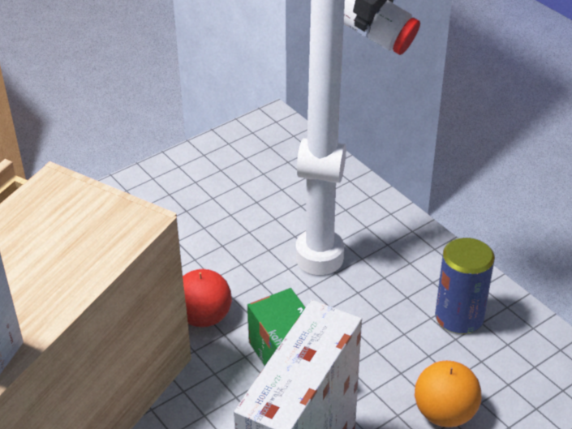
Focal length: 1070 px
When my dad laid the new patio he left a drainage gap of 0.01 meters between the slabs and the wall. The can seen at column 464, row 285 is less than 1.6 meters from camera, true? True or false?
true
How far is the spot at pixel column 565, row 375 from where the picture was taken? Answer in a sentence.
Relative to the camera, the spot at pixel column 565, row 375 sits at a depth of 1.38 meters.
